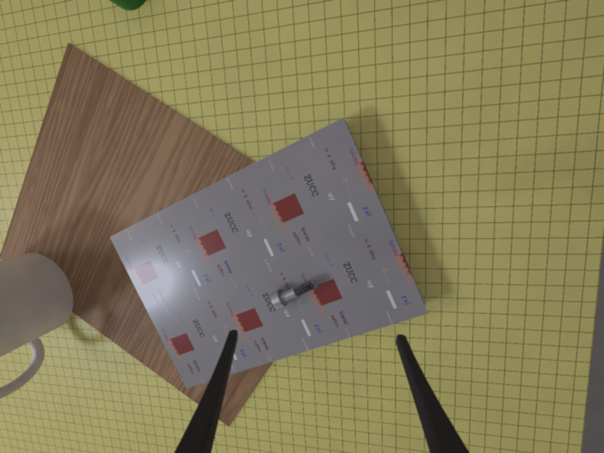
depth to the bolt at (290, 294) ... 264 mm
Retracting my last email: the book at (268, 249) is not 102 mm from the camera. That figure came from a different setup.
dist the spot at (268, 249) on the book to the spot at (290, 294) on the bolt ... 41 mm
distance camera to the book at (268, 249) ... 274 mm
